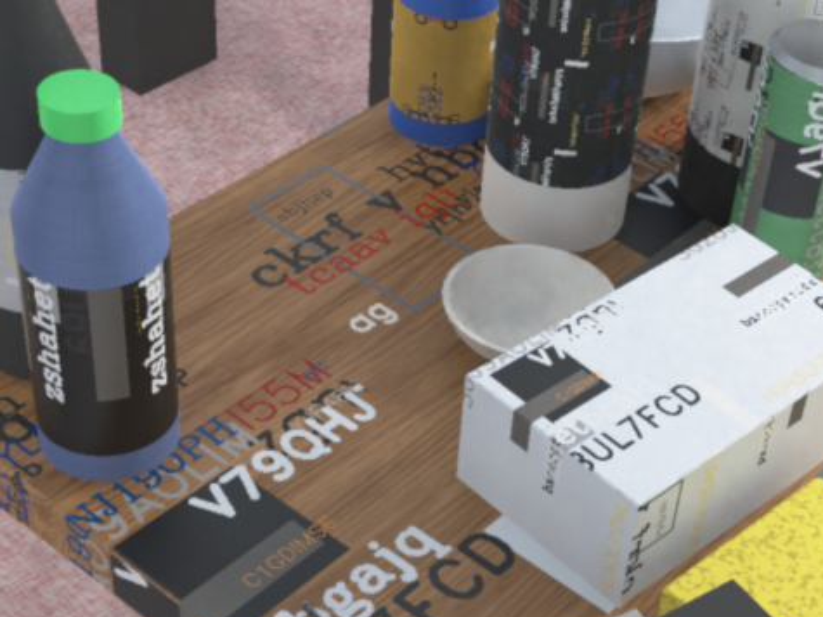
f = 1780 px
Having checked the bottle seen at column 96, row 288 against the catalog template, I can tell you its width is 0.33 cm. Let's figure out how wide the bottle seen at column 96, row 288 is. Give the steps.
0.33 cm can't be right, so I'll go by the picture.
Depth: about 70.5 cm
Opposite edges: (18, 280), (170, 270)
Apparent size = sqrt((170 - 18)^2 + (280 - 270)^2) = 152 px
True size = depth * apparent size / focal length = 70.5 * 152 / 1780 = 6.0 cm
